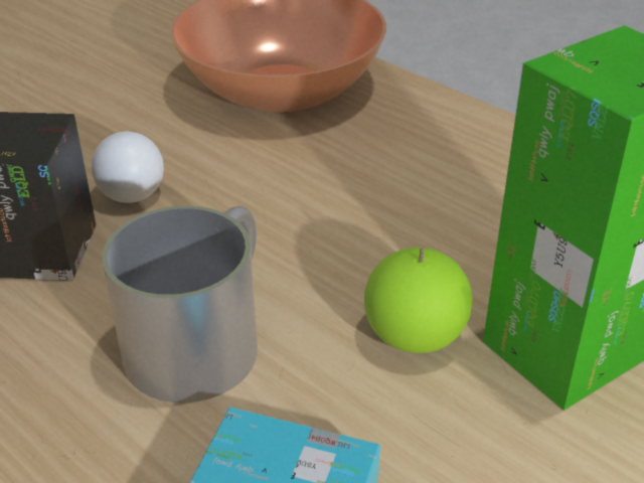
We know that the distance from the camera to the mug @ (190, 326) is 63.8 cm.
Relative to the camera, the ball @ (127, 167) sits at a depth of 83.9 cm.
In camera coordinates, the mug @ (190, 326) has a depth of 63.8 cm.
